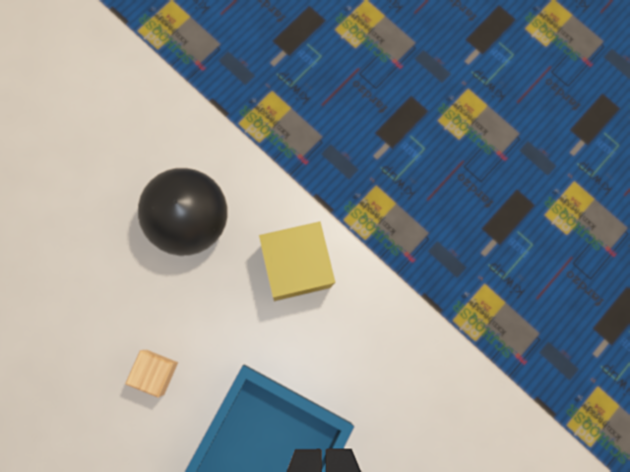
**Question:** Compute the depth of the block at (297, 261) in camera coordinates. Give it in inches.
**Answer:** 17 inches

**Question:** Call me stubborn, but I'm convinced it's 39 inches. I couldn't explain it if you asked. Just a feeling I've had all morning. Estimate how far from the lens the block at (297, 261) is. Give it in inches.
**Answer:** 17 inches

